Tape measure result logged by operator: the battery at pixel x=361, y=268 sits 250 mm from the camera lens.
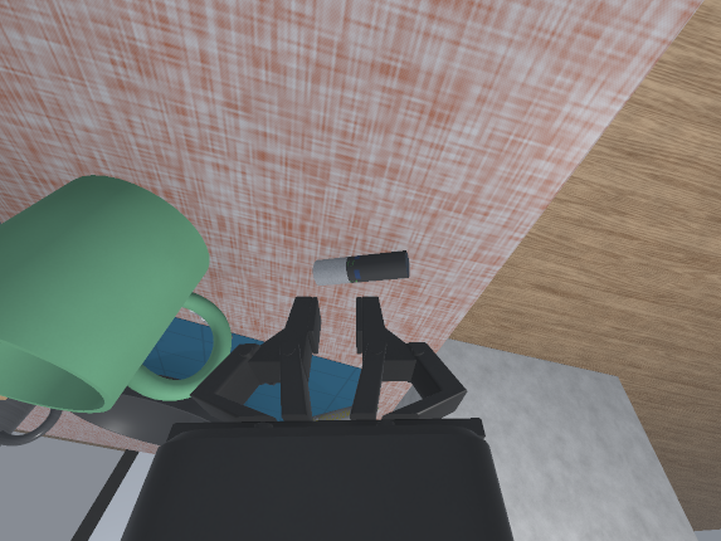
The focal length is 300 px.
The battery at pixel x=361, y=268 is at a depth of 250 mm.
